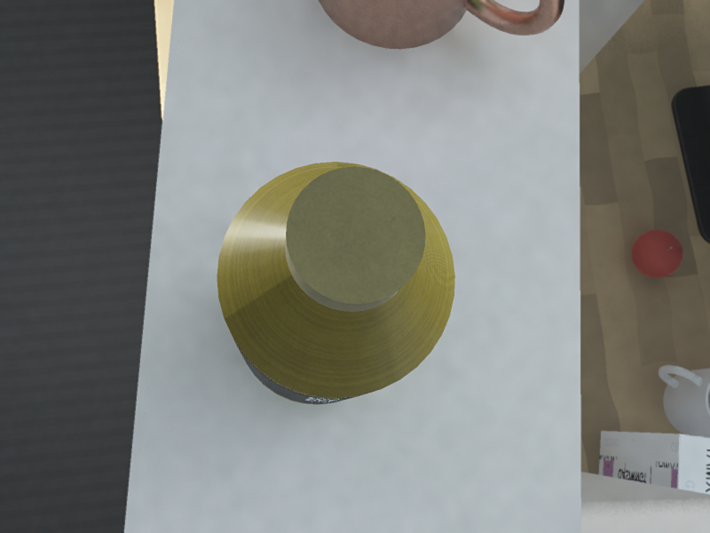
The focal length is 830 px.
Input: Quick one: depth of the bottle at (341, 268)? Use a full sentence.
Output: Seen from the camera, the bottle at (341, 268) lies at a depth of 0.175m.
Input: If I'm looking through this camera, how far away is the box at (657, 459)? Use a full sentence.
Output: The range from the camera to the box at (657, 459) is 0.878m.
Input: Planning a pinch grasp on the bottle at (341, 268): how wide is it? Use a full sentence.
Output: For the bottle at (341, 268), the width is 0.064m.
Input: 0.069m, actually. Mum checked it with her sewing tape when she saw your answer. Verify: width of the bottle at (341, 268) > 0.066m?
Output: yes
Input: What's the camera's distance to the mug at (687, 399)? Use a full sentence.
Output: The distance from the camera to the mug at (687, 399) is 1.065m.
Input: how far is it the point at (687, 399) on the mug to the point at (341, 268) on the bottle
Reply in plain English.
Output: Straight-line distance, the point at (687, 399) on the mug to the point at (341, 268) on the bottle: 0.992m.
